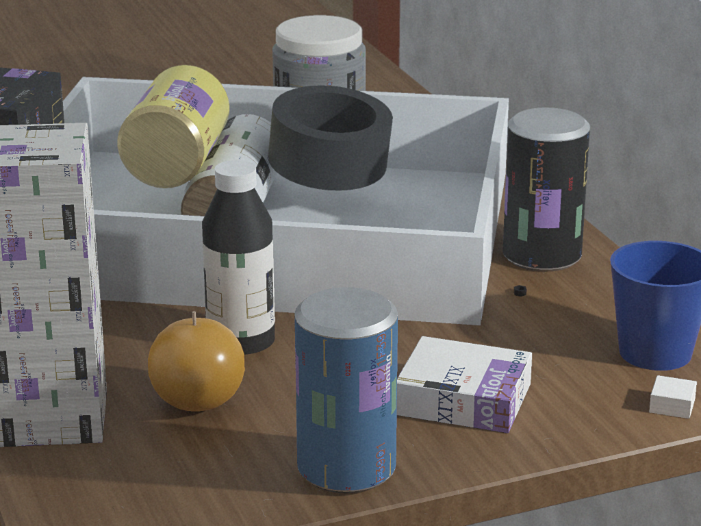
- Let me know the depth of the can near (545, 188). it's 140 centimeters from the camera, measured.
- 140 centimeters
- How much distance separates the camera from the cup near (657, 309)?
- around 125.8 centimeters
